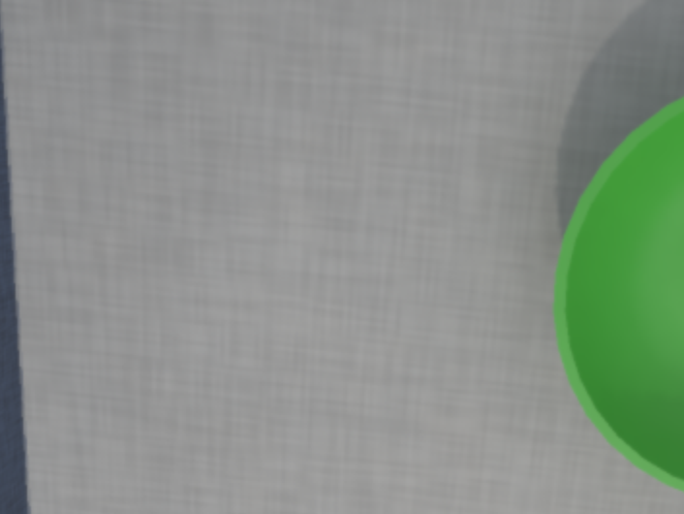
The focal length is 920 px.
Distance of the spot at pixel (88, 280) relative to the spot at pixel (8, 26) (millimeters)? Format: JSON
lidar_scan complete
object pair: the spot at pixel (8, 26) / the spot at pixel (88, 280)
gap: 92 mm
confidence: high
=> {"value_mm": 92}
